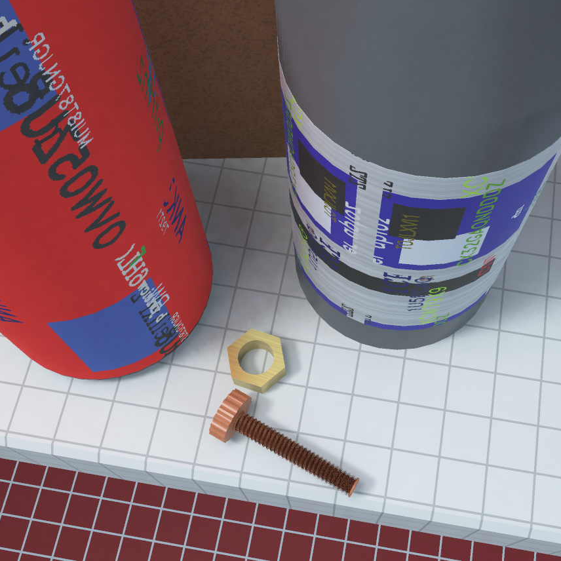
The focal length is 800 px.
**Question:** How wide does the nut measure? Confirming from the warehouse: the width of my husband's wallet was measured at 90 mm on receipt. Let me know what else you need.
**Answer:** 13 mm

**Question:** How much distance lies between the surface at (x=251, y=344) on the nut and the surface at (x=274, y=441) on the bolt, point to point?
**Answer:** 25 mm

